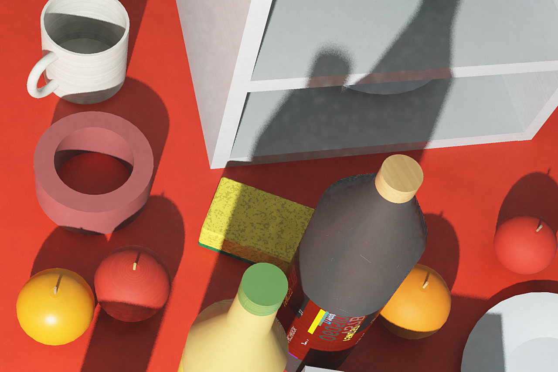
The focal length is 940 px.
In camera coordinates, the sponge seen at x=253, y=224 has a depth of 91.9 cm.
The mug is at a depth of 102.7 cm.
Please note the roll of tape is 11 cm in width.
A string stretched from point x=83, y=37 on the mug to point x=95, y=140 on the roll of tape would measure 14.5 cm.
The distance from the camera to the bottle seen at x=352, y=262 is 68.4 cm.
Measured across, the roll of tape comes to 11 cm.
